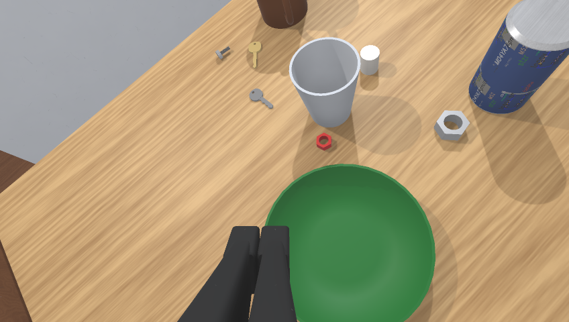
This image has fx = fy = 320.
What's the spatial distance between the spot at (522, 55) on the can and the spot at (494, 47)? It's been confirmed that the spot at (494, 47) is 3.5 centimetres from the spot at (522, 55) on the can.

Straight line: 3.5 centimetres.

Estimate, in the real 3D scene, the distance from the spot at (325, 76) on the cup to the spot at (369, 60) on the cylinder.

It comes to 6.3 centimetres.

